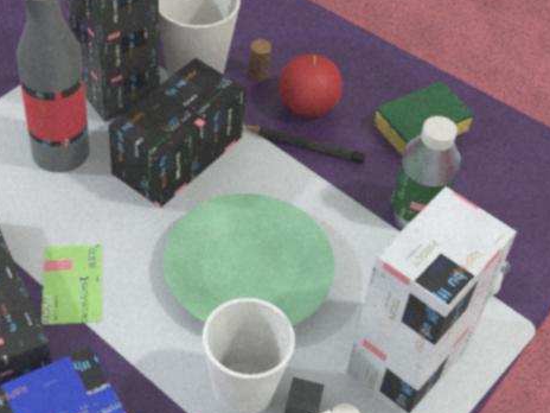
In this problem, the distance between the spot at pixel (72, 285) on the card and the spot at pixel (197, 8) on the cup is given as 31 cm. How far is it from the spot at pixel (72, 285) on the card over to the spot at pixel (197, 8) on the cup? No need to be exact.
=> 31 cm.
